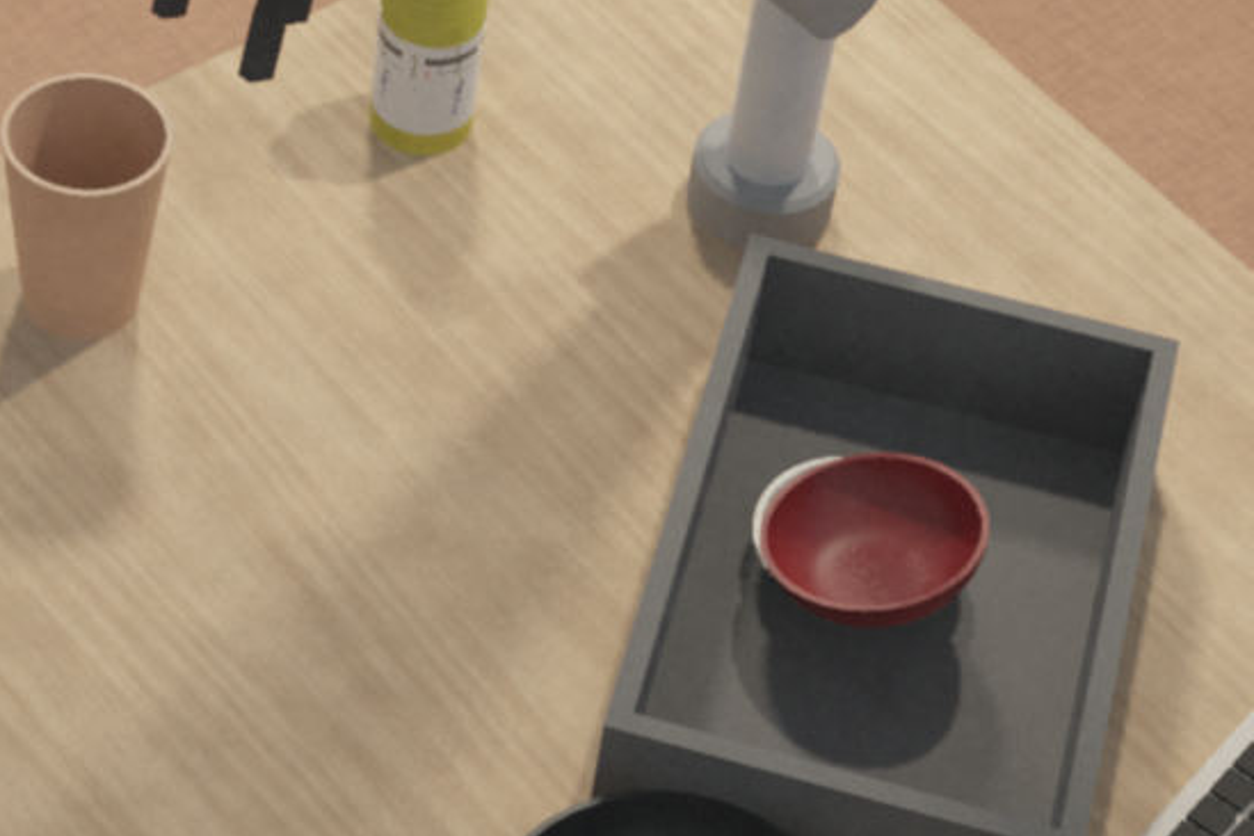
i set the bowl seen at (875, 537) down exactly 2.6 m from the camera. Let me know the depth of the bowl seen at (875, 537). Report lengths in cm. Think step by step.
Distance from the camera = 260.0 cm, as given
No estimate is needed, so the answer is 260.0 cm.
